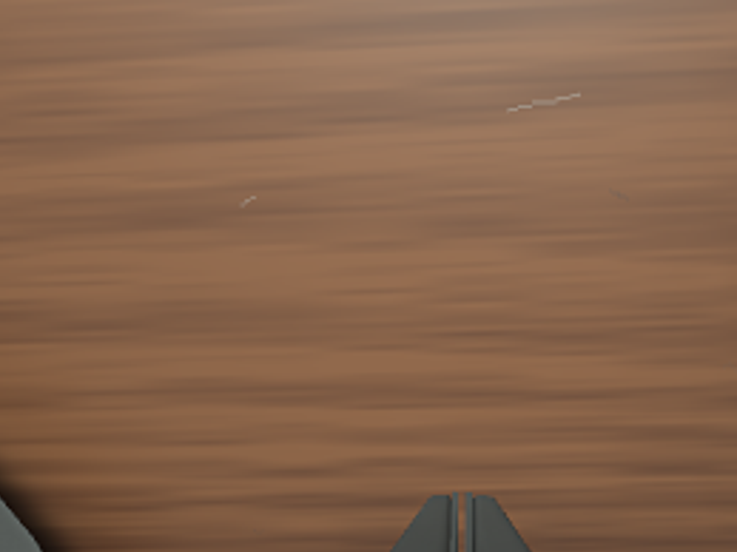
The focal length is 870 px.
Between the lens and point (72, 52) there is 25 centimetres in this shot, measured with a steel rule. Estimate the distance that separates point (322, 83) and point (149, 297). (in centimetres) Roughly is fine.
Around 8 centimetres.
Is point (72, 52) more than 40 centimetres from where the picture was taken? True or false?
False.
